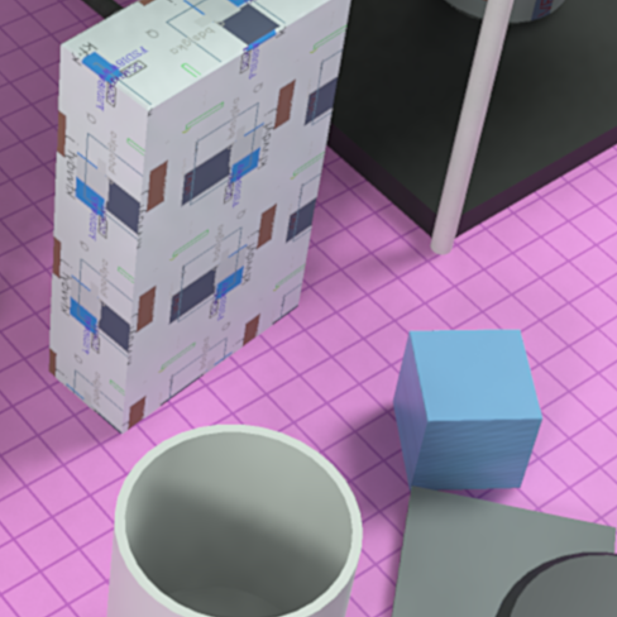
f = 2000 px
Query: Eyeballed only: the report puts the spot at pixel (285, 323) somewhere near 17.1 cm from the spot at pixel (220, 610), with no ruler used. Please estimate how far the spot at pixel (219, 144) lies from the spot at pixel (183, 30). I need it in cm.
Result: 4.3 cm
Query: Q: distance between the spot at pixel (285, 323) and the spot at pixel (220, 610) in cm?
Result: 13.8 cm
